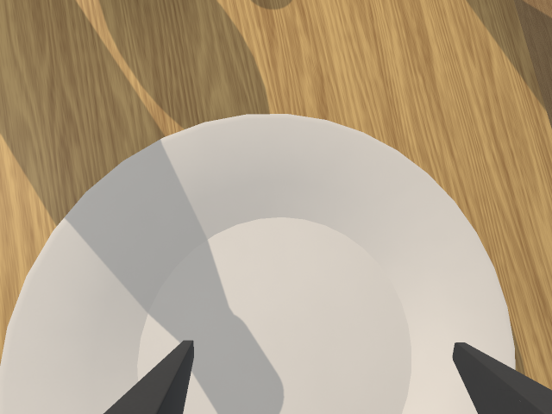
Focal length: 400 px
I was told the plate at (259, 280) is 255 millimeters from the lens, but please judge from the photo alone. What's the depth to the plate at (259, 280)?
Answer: 217 millimeters
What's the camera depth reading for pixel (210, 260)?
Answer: 213 millimeters
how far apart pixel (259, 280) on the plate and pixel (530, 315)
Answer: 178 millimeters
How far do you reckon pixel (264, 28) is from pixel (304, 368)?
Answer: 201 millimeters
